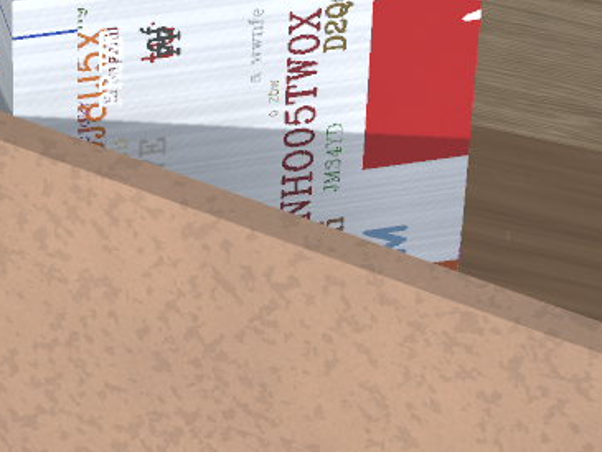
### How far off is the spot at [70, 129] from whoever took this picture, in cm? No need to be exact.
52 cm.

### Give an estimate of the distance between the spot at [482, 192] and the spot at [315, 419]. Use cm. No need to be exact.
28 cm.

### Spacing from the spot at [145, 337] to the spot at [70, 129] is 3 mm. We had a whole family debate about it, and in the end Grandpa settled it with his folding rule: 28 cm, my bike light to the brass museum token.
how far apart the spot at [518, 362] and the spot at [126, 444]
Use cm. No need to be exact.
7 cm.

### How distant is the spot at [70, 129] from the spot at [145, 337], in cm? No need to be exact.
That 3 mm doesn't fit this picture. I'd estimate 3 cm.

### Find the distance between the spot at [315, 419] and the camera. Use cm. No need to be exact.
52 cm.

